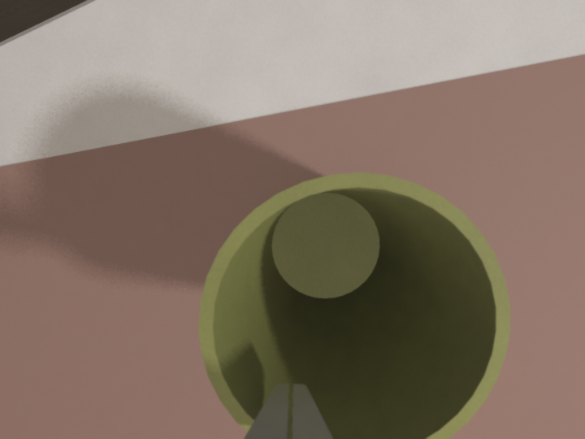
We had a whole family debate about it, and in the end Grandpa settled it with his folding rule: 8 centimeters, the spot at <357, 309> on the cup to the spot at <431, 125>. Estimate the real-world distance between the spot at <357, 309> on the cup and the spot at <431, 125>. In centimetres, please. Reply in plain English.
No need to estimate: it's 8 centimeters.
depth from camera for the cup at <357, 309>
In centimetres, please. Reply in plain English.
That's 20 centimeters.
